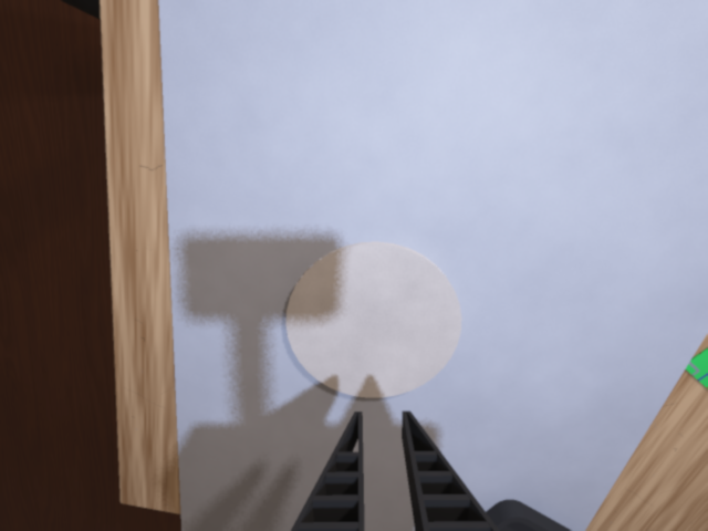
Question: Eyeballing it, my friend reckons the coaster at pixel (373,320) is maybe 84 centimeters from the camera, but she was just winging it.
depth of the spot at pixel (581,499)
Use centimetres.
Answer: 23.1 centimeters

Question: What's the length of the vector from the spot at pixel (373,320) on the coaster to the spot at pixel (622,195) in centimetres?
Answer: 14.1 centimeters

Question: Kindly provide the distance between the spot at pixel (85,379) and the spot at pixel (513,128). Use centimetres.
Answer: 169 centimeters

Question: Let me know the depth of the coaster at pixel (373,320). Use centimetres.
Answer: 18.3 centimeters

